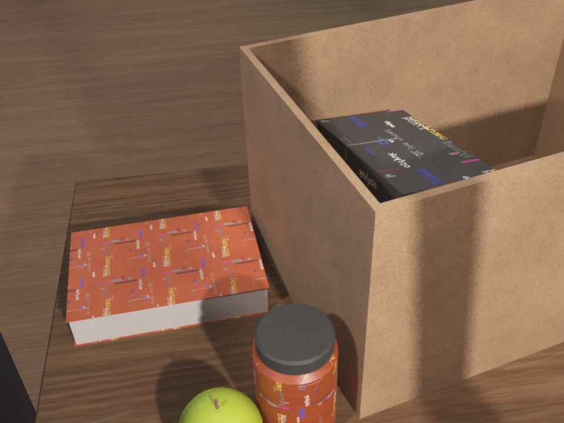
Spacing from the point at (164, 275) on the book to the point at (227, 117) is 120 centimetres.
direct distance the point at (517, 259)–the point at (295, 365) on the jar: 14.6 centimetres
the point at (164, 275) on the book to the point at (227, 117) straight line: 120 centimetres
